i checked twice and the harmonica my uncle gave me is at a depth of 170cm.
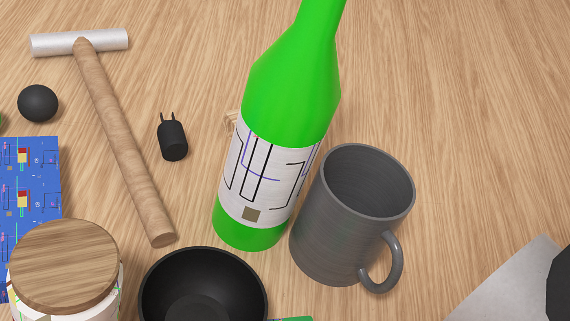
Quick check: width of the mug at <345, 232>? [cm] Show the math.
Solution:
Distance ≈ 51.7 cm
Edge pixels: (301, 206), (401, 224)
Size in the image = √((401 - 301)² + (224 - 206)²) = 102 px
Focal length ≈ 570 px
Real size = distance · size in the image / focal length = 51.7 · 102 / 570 = 9.3 cm
